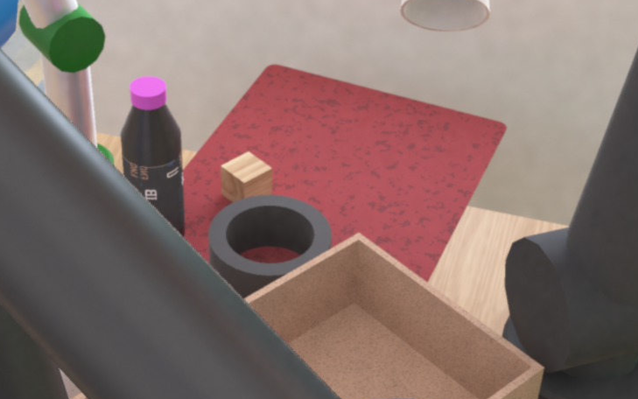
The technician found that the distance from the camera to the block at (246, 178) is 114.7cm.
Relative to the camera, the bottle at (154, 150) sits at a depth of 105cm.
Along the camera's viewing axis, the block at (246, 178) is 114.7cm out.
